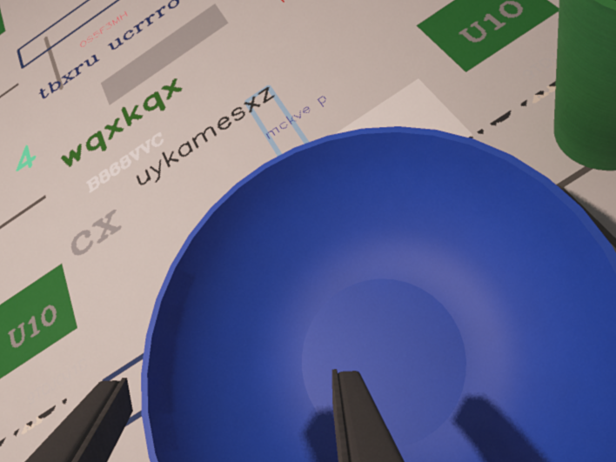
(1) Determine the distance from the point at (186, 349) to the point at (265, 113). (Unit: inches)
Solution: 6.1 in or so.
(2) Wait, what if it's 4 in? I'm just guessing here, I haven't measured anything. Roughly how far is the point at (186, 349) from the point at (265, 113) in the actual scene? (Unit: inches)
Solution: Close to 6.1 in.
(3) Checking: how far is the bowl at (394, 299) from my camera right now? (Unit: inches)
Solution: About 8.6 in from the camera.
